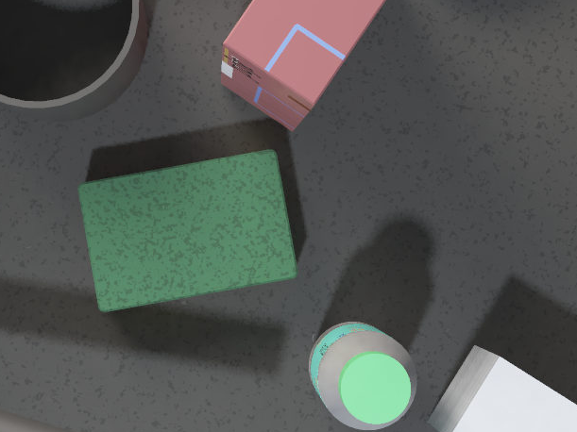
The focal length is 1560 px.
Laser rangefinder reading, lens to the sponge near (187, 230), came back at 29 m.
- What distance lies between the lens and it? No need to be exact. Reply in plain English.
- I think there's been a mix-up: it looks like 29 inches, not 29 m.
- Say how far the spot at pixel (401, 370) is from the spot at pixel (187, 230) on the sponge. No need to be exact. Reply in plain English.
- Close to 5 inches.
